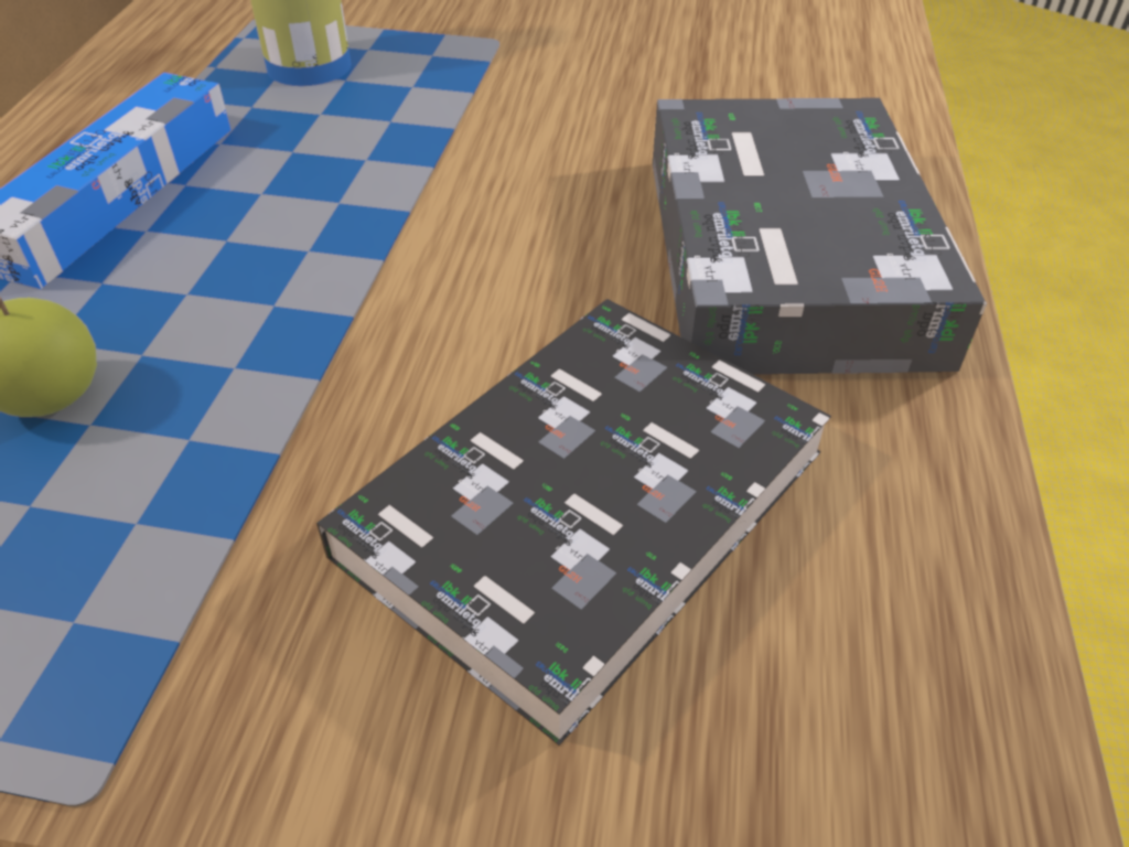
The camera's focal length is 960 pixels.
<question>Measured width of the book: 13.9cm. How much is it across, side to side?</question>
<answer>13.9cm</answer>
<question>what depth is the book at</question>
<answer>about 42cm</answer>
